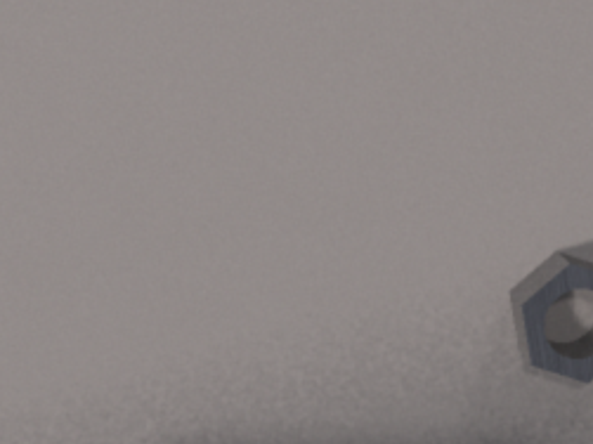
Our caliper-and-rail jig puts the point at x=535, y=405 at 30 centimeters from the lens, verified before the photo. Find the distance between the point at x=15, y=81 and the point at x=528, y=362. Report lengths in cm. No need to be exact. 12
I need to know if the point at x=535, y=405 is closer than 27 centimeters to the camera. no
